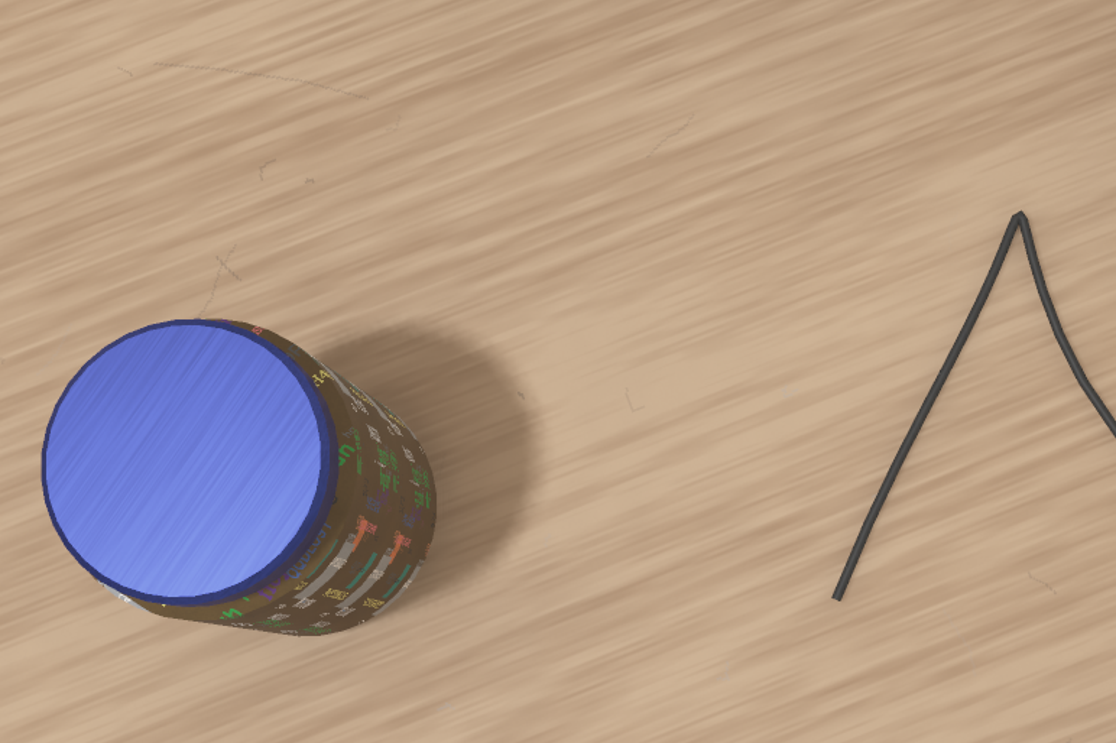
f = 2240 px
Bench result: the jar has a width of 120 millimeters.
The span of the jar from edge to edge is 120 millimeters.
